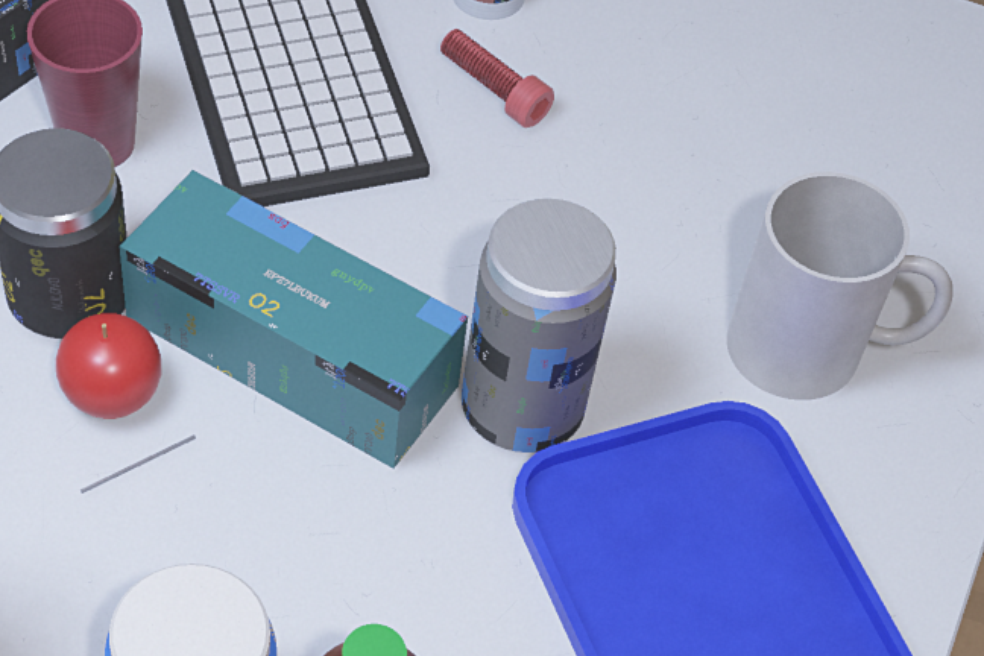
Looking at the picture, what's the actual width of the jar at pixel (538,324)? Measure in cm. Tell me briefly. For the jar at pixel (538,324), the width is 7.1 centimetres.
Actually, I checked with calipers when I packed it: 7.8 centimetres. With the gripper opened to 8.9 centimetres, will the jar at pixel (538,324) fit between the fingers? Yes.
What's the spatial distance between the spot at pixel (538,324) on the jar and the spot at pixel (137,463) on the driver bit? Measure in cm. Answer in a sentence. The straight-line distance between the spot at pixel (538,324) on the jar and the spot at pixel (137,463) on the driver bit is 27.4 centimetres.
